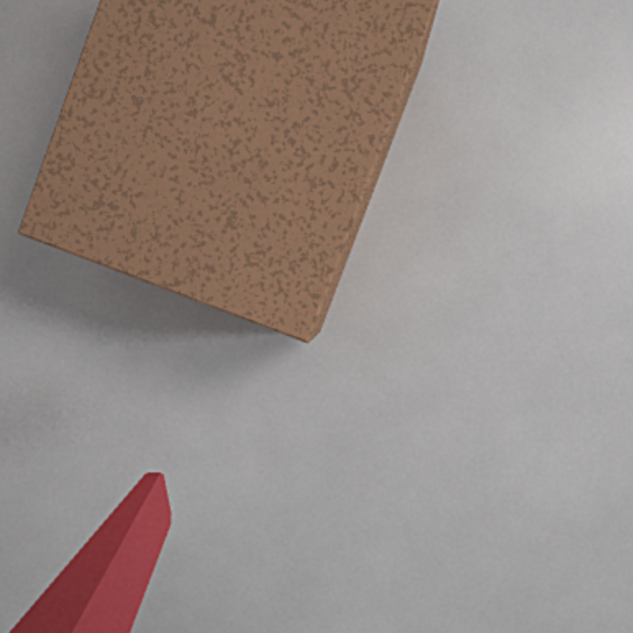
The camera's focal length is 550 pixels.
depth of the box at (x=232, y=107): 161 mm
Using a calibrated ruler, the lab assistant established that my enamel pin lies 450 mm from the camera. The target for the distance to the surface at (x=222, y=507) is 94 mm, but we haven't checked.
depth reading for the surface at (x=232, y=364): 221 mm
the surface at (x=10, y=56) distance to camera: 223 mm
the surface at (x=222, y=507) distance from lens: 223 mm
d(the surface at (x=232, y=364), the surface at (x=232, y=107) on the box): 99 mm
